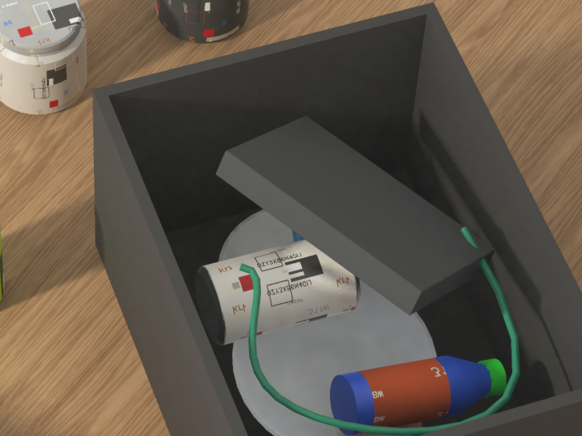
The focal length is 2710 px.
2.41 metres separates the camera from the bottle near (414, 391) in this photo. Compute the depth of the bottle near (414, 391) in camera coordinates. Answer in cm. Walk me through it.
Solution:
Depth = 241.0 cm (your figure)
So the depth is 241.0 cm.
